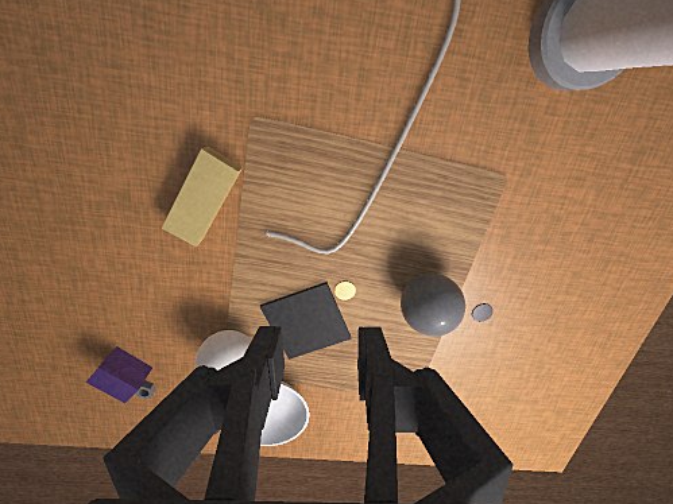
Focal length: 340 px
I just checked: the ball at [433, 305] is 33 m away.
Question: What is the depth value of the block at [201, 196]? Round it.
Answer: Looks like 32 cm.

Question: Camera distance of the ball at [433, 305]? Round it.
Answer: I think there's been a mix-up: it looks like 33 cm, not 33 m.

